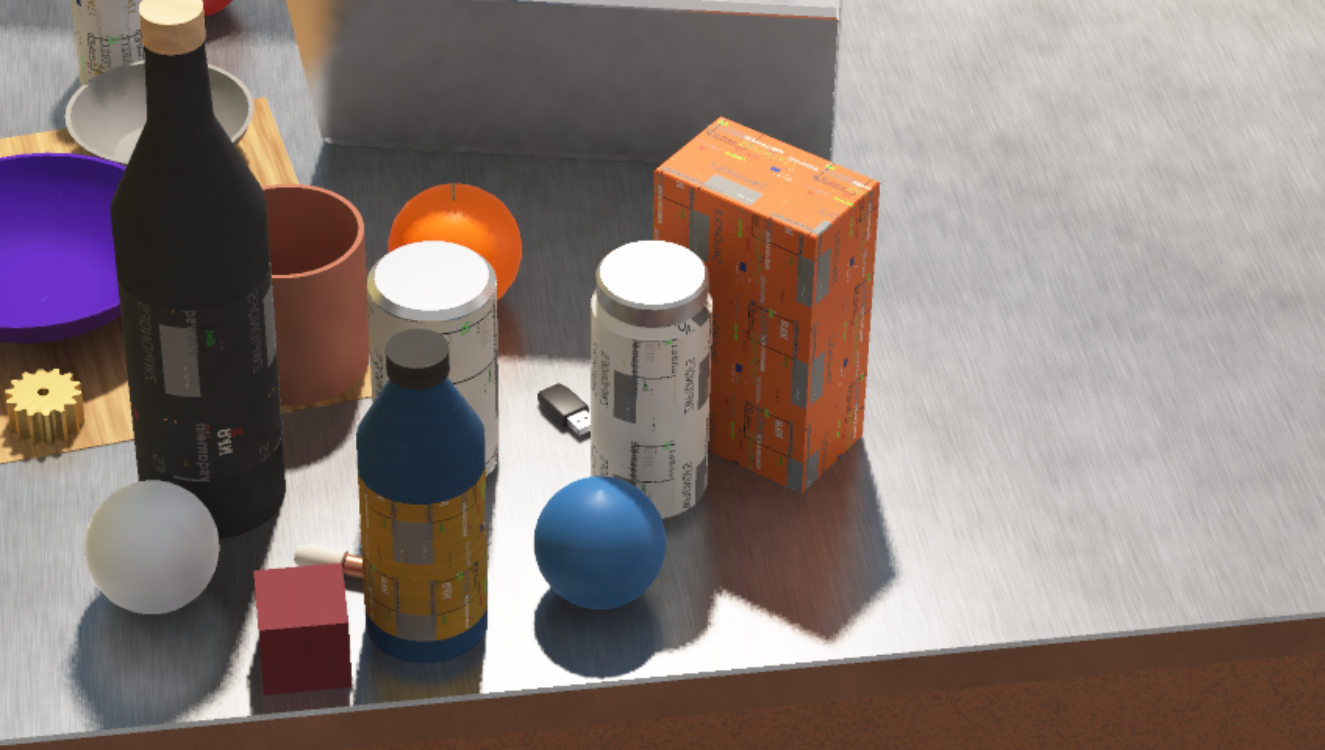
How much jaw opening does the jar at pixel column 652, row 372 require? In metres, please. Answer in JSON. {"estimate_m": 0.06}
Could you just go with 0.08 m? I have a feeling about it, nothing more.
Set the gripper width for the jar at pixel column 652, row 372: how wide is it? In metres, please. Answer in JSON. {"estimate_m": 0.06}
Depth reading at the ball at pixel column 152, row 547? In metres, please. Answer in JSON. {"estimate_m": 1.69}
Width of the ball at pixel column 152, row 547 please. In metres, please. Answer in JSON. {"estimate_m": 0.07}
